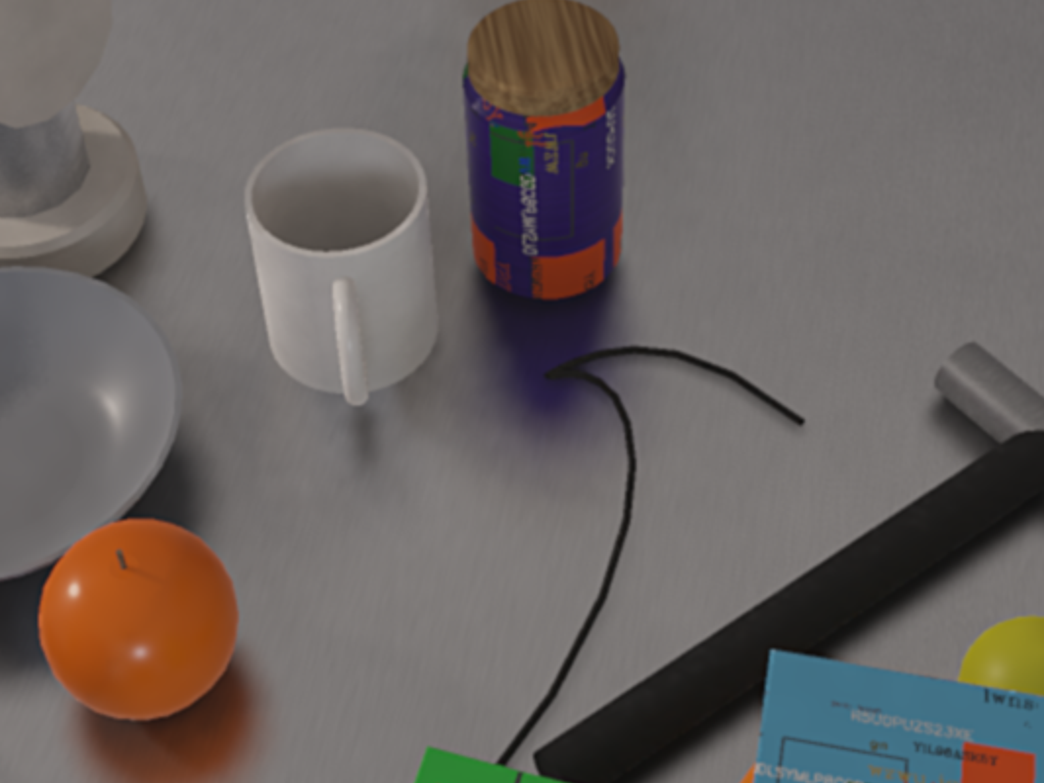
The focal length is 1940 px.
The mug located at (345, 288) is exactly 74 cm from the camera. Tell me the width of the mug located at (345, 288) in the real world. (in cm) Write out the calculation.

Depth ≈ 74.0 cm (given)
Edges: (259, 274), (431, 259)
Apparent size = √((431 - 259)² + (274 - 259)²) = 173 px
Real size = depth × apparent size / focal length = 74.0 × 173 / 1940 = 6.6 cm
